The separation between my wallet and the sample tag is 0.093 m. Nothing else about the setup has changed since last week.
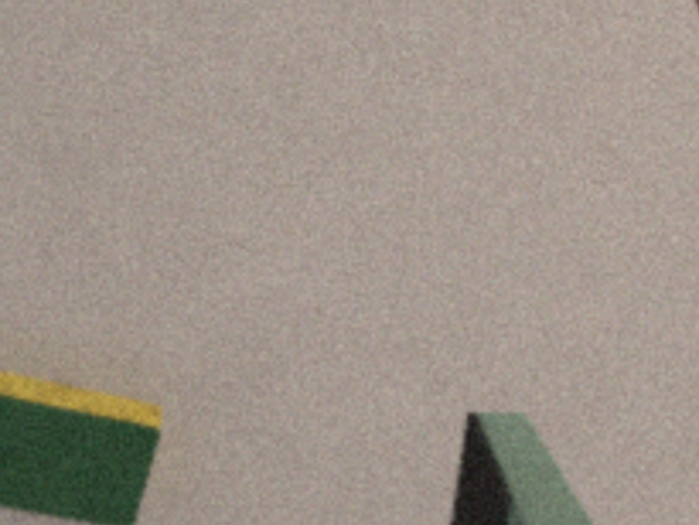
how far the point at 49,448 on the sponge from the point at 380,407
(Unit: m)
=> 0.153
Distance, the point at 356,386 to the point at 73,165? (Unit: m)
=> 0.16
